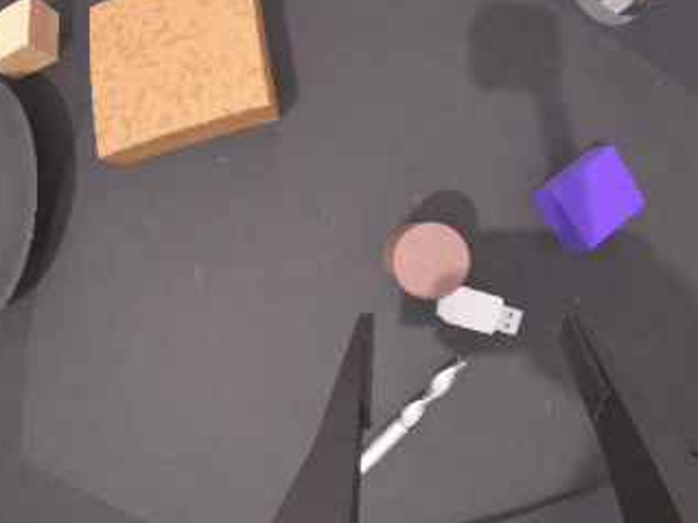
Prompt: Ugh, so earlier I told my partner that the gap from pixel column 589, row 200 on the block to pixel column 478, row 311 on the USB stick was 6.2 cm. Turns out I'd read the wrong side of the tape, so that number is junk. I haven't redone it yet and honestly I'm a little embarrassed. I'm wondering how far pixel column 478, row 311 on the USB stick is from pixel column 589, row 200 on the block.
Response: 7.2 cm

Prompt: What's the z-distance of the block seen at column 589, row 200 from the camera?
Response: 17.8 cm

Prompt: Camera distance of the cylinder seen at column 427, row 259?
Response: 16.2 cm

